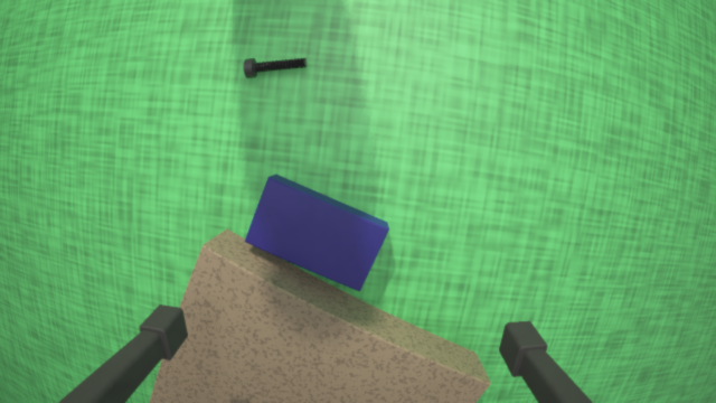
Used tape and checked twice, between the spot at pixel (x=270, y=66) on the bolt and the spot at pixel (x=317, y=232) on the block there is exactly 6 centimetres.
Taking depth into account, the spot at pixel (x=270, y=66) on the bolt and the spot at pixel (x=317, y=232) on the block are 6 centimetres apart.
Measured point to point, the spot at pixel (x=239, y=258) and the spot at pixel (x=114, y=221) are 7 centimetres apart.
